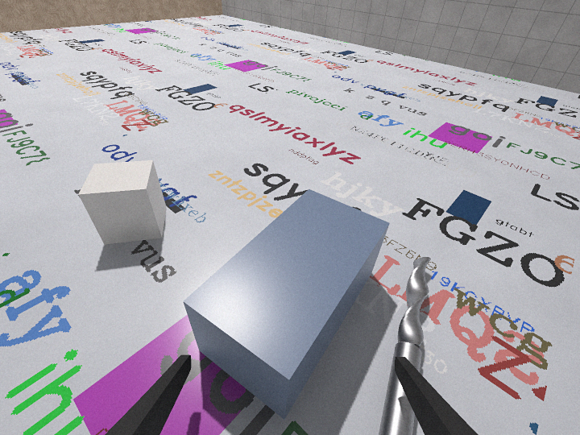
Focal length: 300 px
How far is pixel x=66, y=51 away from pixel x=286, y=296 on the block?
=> Roughly 67.6 centimeters
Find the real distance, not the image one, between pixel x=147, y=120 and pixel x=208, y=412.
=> Roughly 31.6 centimeters
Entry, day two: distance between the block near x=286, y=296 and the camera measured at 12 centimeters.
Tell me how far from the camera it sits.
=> 12 centimeters
